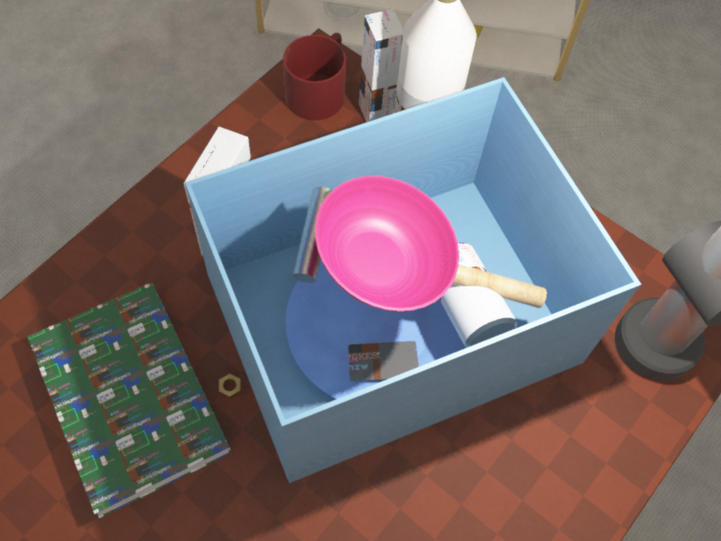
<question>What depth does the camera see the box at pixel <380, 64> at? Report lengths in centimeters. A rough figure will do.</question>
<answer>About 113 centimeters</answer>
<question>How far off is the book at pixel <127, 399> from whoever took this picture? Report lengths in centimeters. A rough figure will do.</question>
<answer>About 101 centimeters</answer>
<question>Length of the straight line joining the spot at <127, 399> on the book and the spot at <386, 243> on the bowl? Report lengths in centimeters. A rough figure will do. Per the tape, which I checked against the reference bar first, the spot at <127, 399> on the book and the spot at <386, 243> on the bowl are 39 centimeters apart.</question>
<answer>39 centimeters</answer>
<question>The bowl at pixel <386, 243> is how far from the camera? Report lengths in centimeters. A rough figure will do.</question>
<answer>About 104 centimeters</answer>
